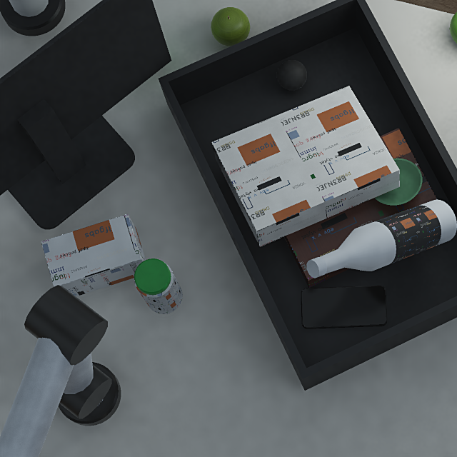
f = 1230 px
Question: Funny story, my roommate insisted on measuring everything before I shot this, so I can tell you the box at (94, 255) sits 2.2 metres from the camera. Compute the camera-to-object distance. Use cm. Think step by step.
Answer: Distance = 220.0 cm, as given
Answer: 220.0 cm
